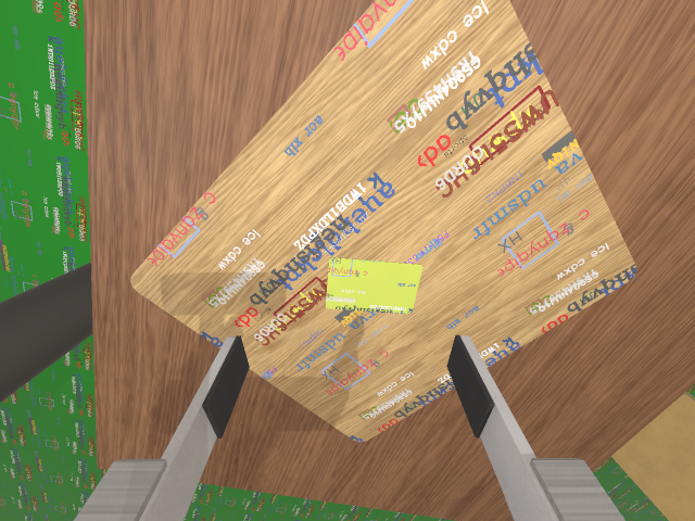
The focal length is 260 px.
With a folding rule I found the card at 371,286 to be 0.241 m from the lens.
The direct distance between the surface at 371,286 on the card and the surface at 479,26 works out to 0.202 m.
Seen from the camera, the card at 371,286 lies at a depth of 0.241 m.
